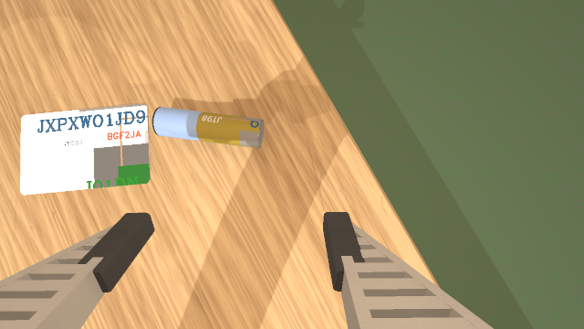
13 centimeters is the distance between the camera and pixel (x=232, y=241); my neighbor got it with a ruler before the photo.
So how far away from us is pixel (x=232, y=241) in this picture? 13 centimeters
